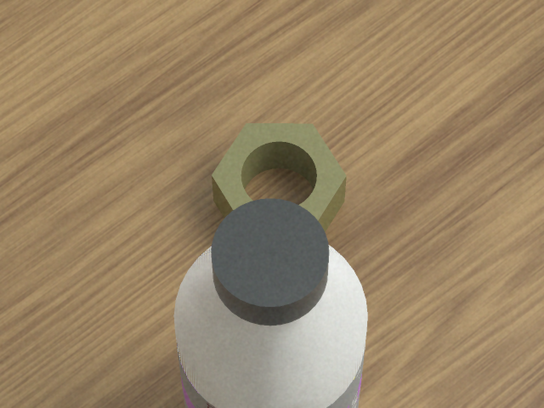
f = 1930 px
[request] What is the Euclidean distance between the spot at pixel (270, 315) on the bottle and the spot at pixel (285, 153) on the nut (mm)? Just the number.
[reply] 166
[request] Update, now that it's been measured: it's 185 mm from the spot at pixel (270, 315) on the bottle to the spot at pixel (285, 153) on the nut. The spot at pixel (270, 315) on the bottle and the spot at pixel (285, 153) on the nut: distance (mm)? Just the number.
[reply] 185
